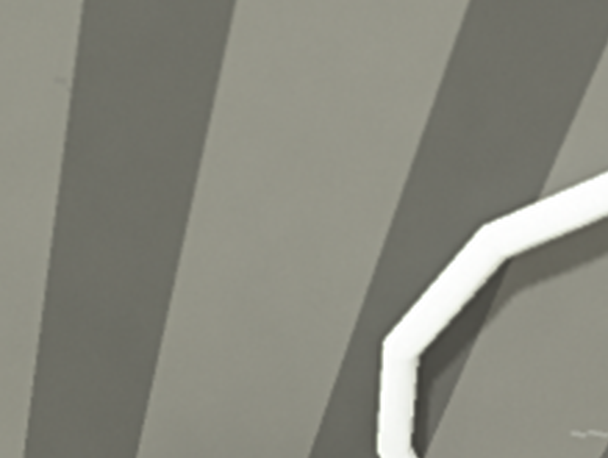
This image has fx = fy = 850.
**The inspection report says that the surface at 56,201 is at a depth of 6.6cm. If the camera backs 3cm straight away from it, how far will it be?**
9.6cm.

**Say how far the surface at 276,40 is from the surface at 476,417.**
Approx. 3.9cm.

